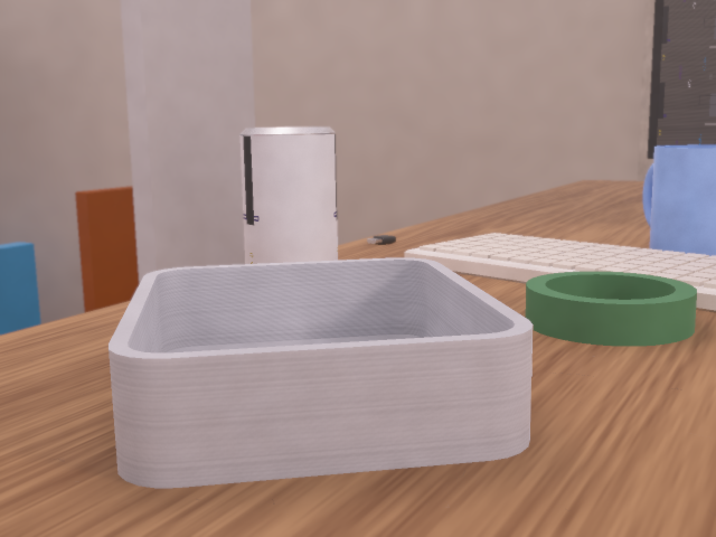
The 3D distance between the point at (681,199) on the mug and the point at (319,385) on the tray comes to 48 cm.
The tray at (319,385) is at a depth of 28 cm.
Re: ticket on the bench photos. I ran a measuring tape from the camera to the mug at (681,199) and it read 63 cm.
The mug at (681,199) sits 63 cm from the camera.
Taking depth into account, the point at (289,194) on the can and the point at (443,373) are 26 cm apart.
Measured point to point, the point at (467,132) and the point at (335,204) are 370 cm apart.
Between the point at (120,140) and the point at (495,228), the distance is 308 cm.
